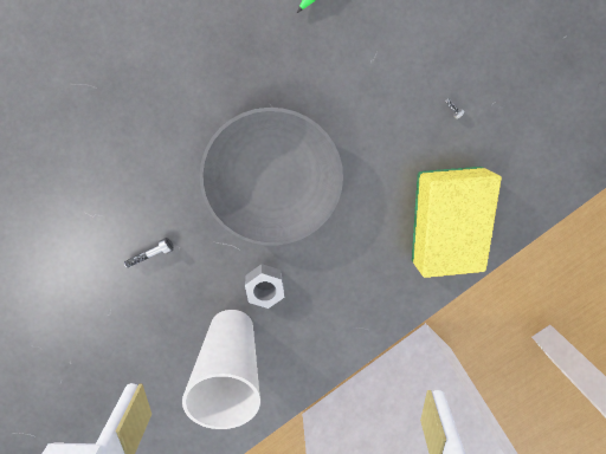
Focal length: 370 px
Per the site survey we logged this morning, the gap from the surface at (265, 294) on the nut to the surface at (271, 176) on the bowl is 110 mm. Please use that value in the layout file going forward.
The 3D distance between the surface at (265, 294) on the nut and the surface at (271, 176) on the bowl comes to 110 mm.
